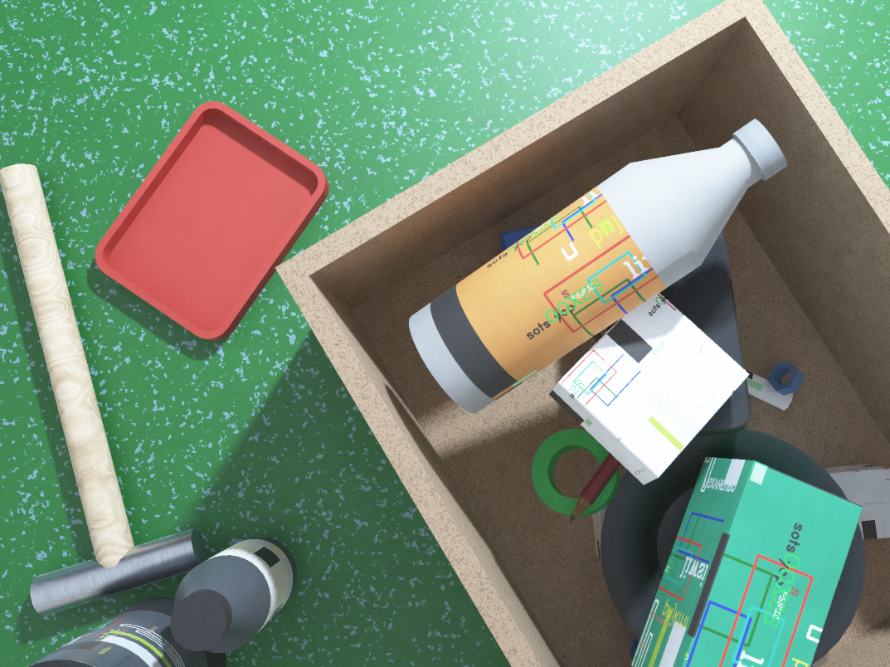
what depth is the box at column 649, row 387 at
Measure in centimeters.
about 48.5cm

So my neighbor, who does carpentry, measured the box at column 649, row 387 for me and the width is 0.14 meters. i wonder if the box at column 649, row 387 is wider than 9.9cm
yep

